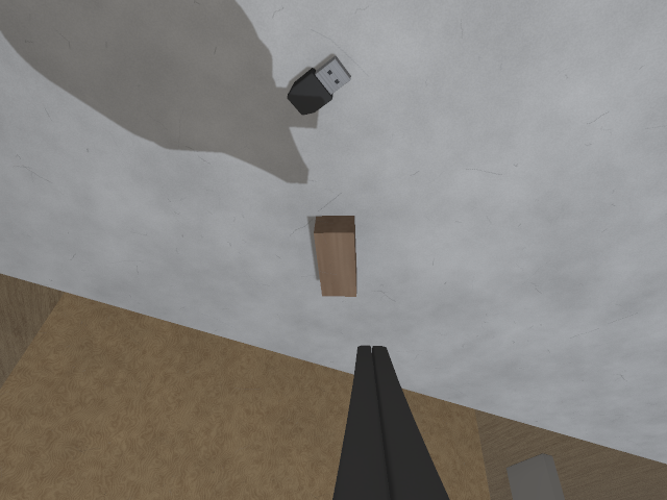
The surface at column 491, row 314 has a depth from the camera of 32cm.
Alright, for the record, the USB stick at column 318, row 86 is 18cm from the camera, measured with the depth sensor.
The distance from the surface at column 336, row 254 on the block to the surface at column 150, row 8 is 14.6cm.
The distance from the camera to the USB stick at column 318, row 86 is 18cm.
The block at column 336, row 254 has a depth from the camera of 24.2cm.
